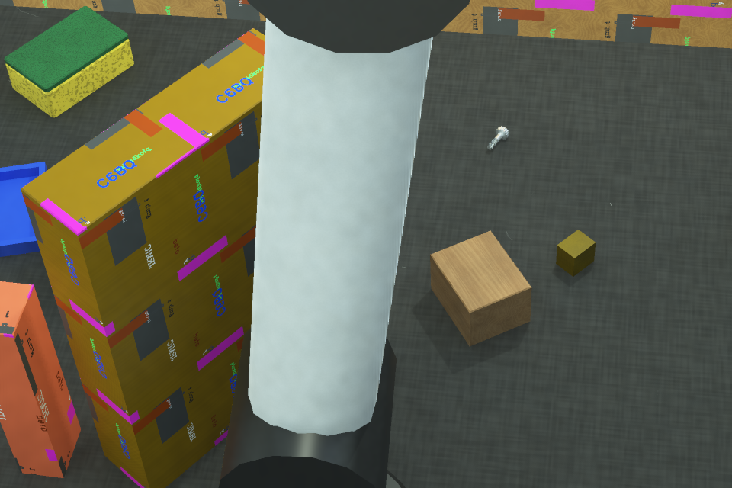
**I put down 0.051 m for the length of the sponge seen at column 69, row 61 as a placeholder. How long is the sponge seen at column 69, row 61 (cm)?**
about 11 cm

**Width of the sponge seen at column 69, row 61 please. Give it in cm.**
about 7.5 cm

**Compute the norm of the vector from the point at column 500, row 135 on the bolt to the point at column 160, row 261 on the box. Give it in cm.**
about 46.7 cm

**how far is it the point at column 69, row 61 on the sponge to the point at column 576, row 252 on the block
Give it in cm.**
about 51 cm

